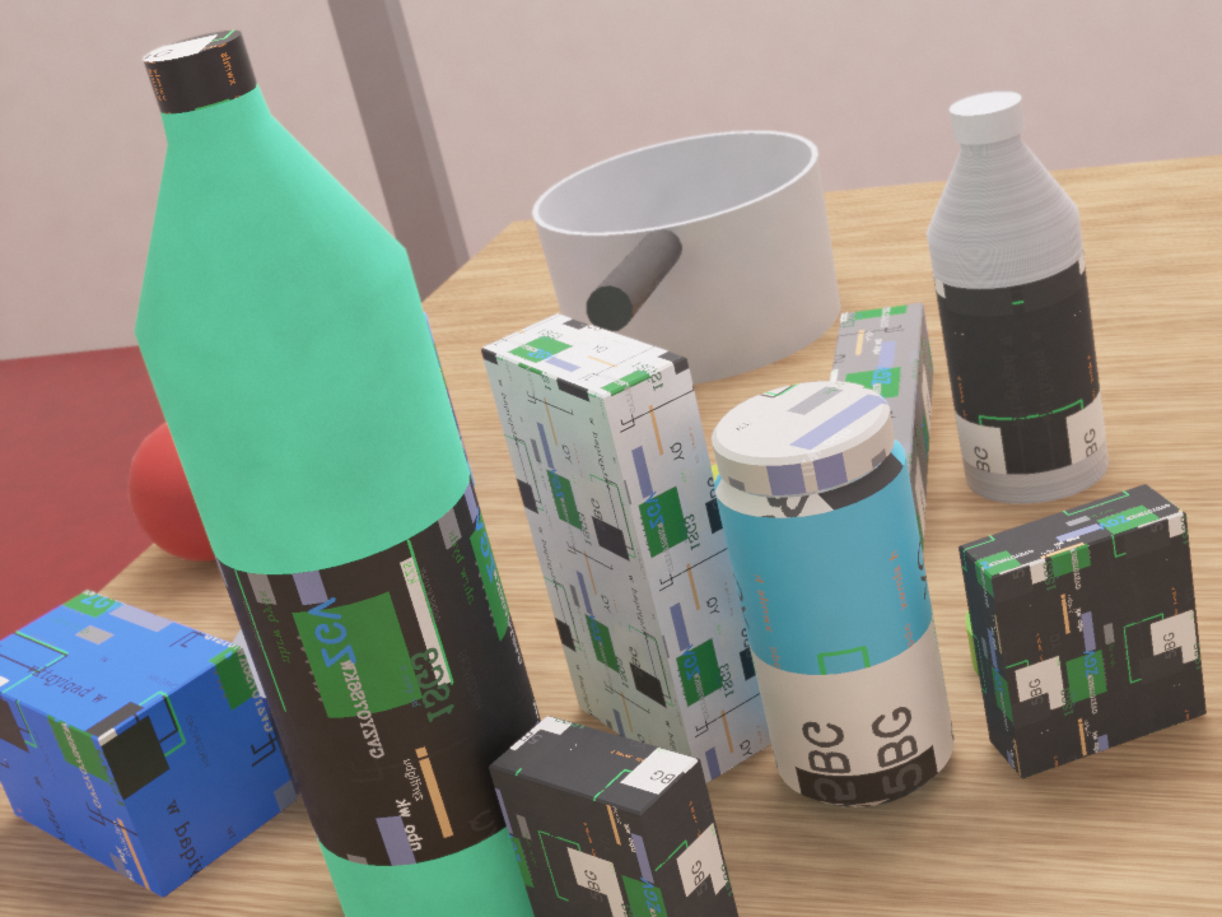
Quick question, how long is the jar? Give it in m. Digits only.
0.15
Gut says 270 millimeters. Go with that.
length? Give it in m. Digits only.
0.15
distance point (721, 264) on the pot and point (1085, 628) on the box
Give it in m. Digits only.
0.419
